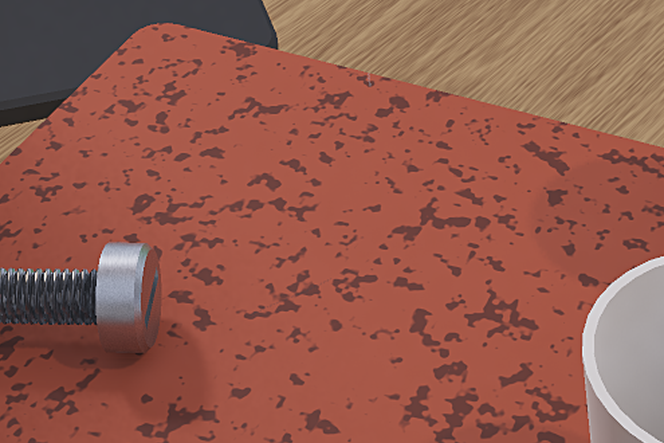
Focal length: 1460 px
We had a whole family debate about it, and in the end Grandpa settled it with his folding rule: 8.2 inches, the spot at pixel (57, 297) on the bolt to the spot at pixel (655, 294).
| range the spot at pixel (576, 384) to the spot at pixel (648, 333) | 3.3 inches |
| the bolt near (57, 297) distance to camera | 19.8 inches |
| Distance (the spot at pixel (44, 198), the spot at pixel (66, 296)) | 3.5 inches |
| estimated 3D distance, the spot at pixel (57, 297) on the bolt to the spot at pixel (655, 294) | 8.2 inches |
